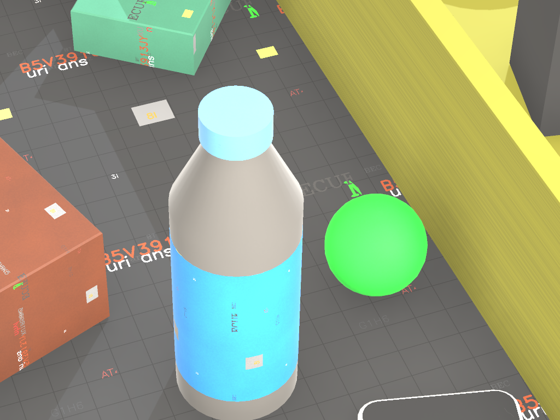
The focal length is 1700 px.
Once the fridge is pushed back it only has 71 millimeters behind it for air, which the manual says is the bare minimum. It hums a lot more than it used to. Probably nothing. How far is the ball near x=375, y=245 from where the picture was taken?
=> 794 millimeters
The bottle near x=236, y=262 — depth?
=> 697 millimeters
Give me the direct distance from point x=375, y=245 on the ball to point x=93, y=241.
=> 131 millimeters
